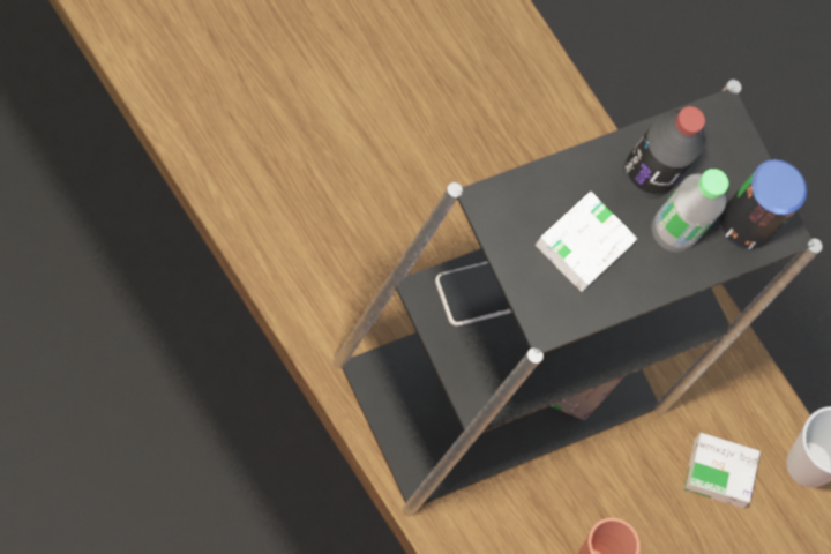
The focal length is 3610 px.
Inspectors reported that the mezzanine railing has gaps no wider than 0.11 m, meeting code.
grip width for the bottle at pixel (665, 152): 0.06 m
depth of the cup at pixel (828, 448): 4.82 m
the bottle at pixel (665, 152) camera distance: 4.1 m
